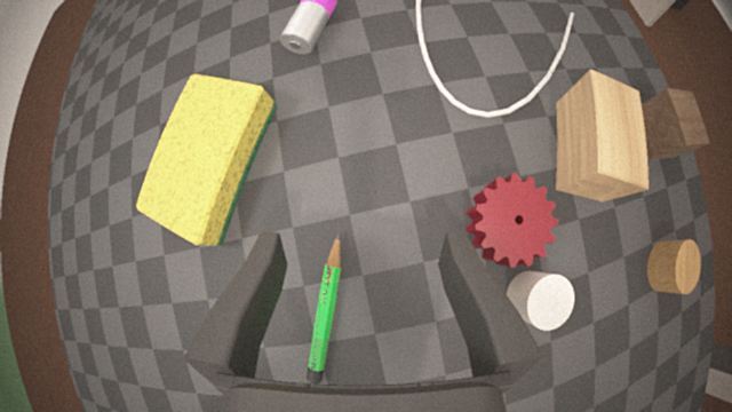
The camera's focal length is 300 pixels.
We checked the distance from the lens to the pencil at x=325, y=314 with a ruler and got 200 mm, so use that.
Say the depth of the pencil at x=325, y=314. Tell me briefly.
I'll go with the given 200 mm.
